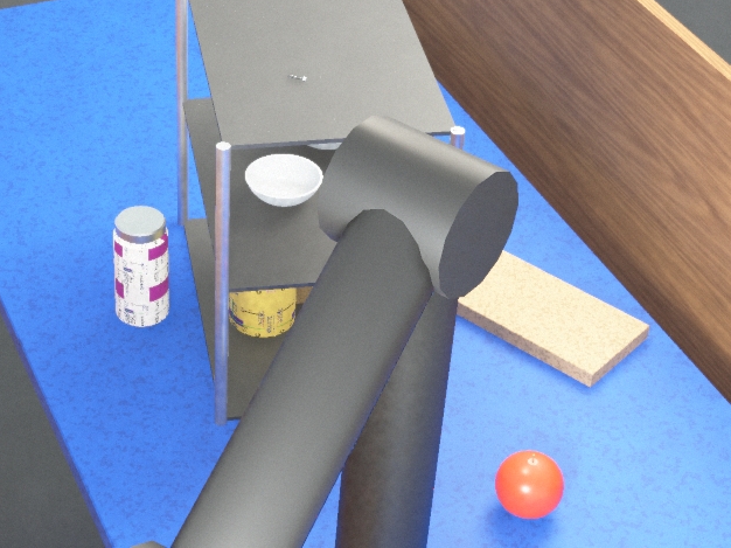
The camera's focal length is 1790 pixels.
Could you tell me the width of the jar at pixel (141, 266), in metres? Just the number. 0.06
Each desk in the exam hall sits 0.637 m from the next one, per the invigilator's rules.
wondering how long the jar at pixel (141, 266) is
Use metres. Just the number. 0.15
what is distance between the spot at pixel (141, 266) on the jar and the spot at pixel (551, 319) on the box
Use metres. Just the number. 0.51
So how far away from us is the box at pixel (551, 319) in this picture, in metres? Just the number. 2.2
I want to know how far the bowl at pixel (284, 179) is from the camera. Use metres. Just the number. 2.12
